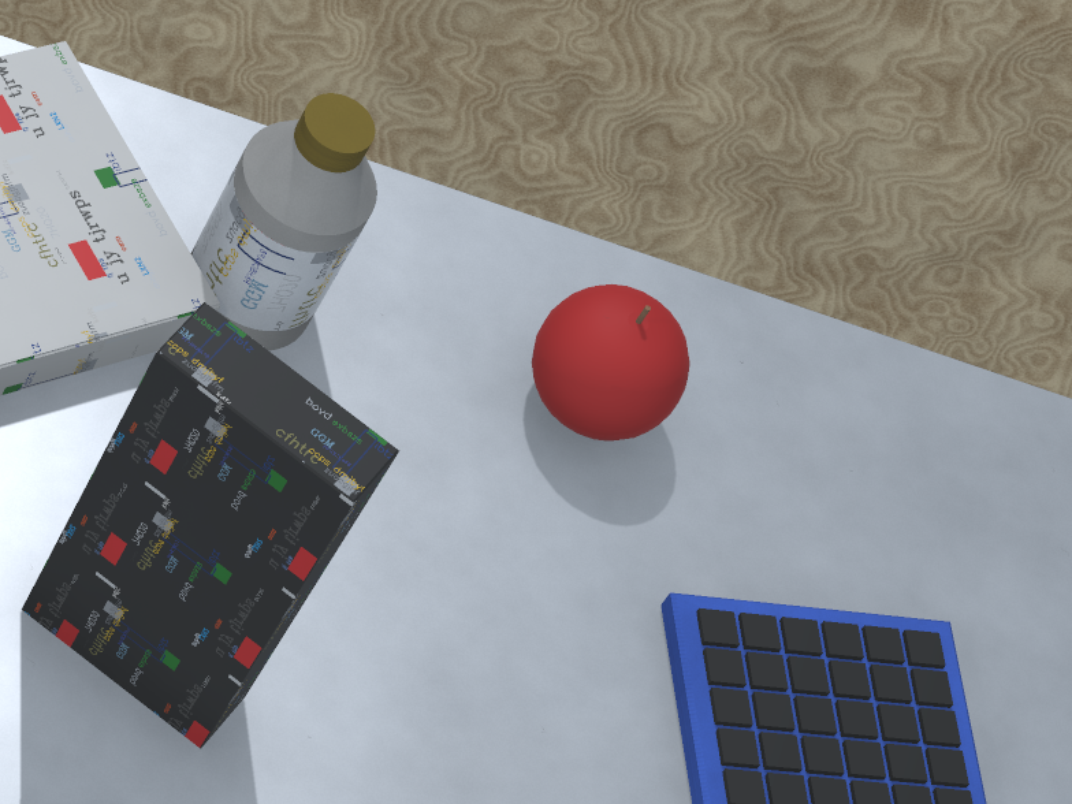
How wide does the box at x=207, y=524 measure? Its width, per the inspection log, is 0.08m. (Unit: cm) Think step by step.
Real size = 8.0 cm (given)
There's nothing to calculate: the width is 8.0 cm.
